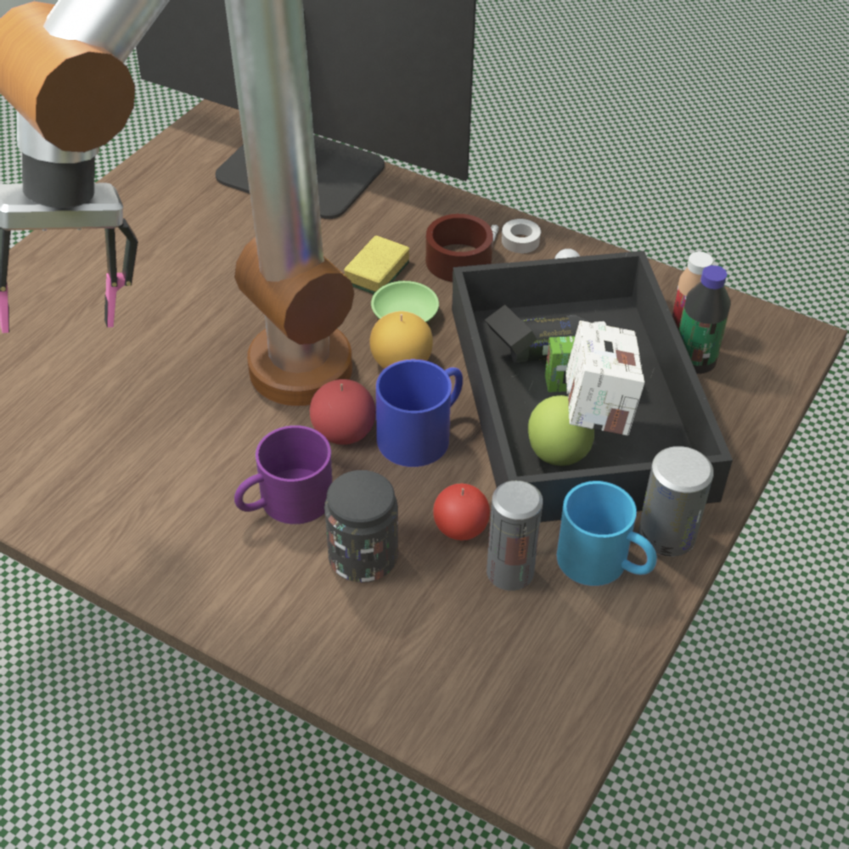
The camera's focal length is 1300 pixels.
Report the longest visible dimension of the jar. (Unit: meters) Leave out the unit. 0.13
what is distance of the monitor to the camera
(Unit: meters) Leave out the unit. 1.8
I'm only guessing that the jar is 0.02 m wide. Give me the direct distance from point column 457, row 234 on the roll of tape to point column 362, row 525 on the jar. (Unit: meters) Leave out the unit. 0.62
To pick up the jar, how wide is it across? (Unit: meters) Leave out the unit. 0.08
